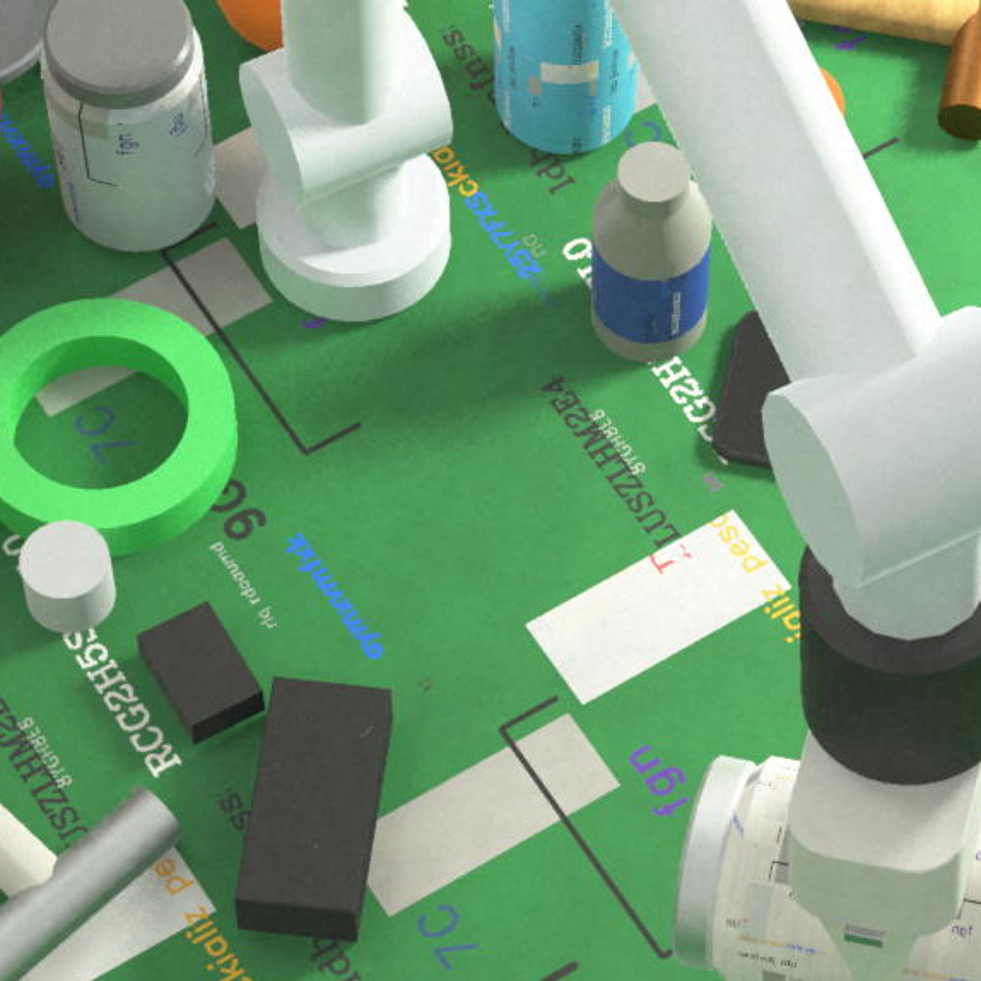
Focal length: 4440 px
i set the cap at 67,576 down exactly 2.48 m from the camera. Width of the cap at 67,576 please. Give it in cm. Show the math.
Distance from the camera ≈ 248.0 cm (your figure)
Opposite edges: (25, 585), (110, 568)
Apparent span = √((110 - 25)² + (585 - 568)²) = 87 px
True span = distance from the camera × apparent span / focal length = 248.0 × 87 / 4440 = 4.9 cm
